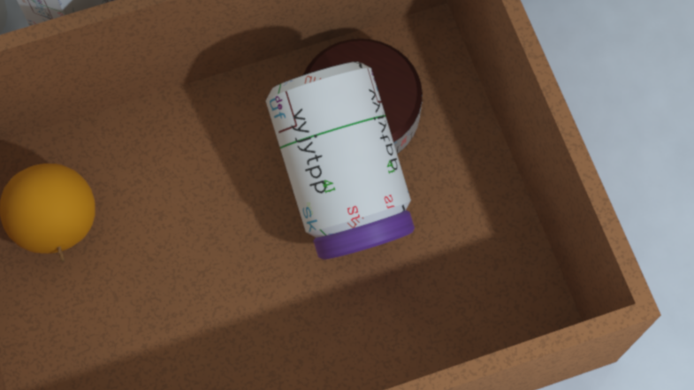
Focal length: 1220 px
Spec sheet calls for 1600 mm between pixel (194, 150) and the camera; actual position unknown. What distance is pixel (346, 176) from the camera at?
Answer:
754 mm or so.
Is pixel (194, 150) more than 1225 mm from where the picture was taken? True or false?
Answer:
false
